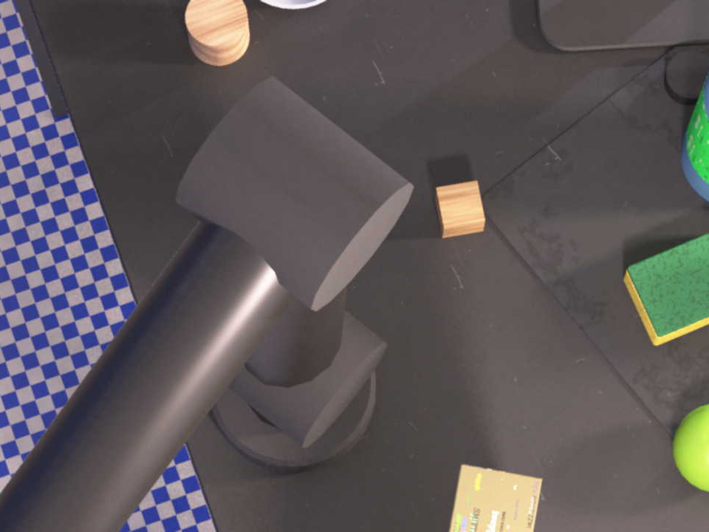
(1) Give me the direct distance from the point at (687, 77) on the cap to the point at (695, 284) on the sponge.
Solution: 0.18 meters.
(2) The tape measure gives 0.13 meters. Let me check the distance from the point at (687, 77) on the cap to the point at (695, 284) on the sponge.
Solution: 0.13 meters.
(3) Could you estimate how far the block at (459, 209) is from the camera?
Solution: 1.68 meters.
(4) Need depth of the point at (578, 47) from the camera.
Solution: 1.72 meters.
